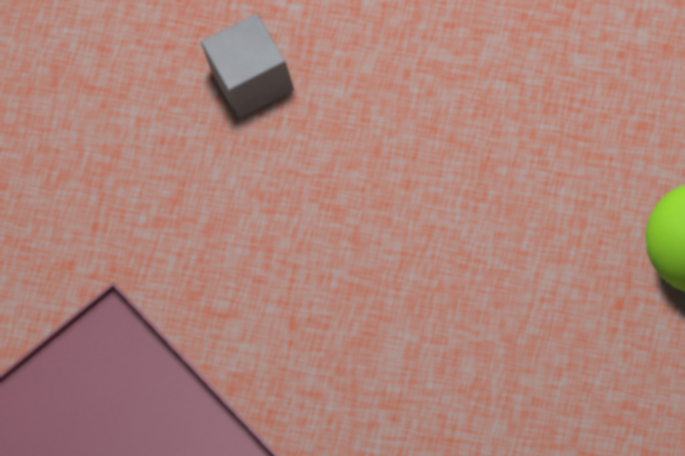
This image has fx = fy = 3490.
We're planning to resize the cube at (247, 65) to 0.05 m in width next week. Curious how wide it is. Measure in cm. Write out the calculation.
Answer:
Depth ≈ 256.2 cm
Edges: (216, 81), (277, 50)
Span in pixels = √((277 − 216)² + (81 − 50)²) = 68 px
Actual span = depth × span in pixels ÷ focal length = 256.2 × 68 ÷ 3490 = 5.0 cm
